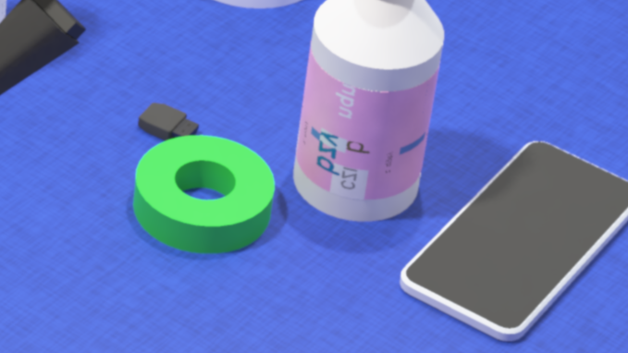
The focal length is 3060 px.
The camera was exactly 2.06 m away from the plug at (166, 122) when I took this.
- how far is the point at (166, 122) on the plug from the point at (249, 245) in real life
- Roughly 0.12 m.
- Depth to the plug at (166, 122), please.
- 2.06 m.
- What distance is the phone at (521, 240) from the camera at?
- Roughly 2.01 m.
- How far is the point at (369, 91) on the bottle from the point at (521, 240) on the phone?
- Roughly 0.15 m.
